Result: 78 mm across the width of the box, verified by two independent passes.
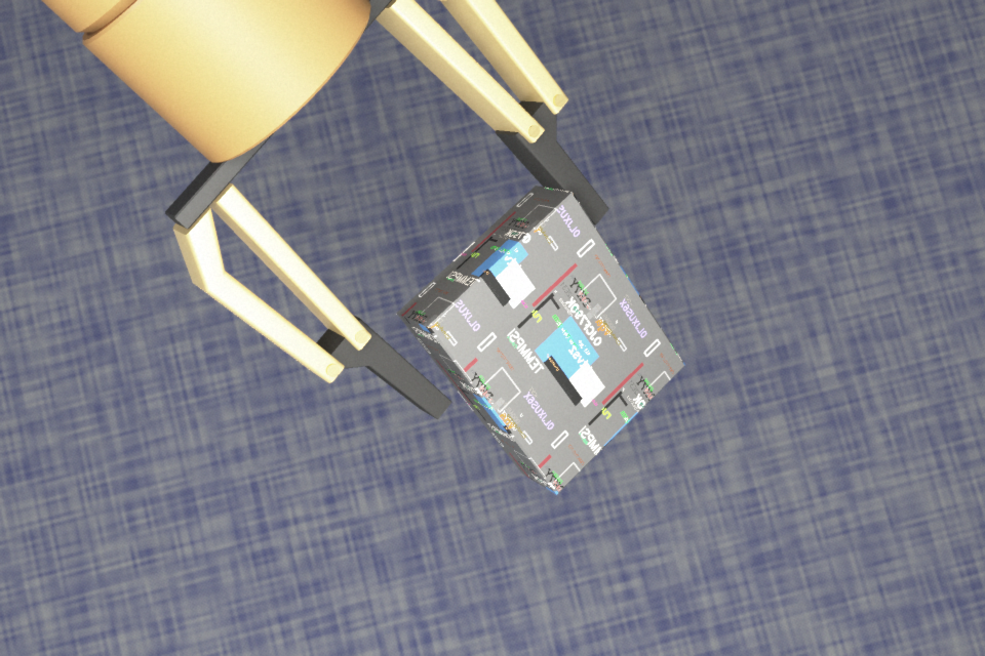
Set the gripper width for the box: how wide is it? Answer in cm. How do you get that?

Physical span = 7.8 cm (from the question)
There's nothing to calculate: the width is 7.8 cm.
